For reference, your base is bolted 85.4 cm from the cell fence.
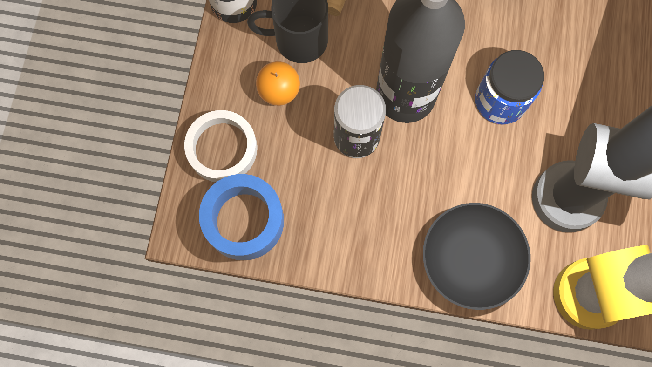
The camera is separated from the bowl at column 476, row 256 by 102.2 cm.
